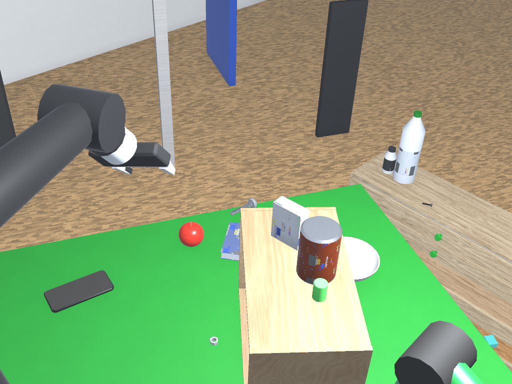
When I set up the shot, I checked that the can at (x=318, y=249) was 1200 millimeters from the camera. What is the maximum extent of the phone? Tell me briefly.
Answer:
166 millimeters end to end.
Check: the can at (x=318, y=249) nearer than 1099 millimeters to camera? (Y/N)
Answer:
N
